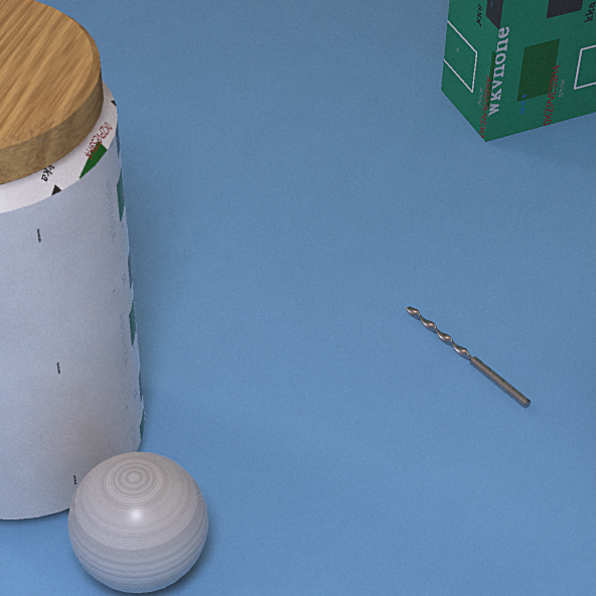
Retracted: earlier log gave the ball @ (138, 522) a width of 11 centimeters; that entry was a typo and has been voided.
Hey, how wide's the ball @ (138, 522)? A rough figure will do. 4 centimeters
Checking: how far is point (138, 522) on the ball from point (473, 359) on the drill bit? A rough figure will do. 15 centimeters
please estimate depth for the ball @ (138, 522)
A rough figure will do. 43 centimeters
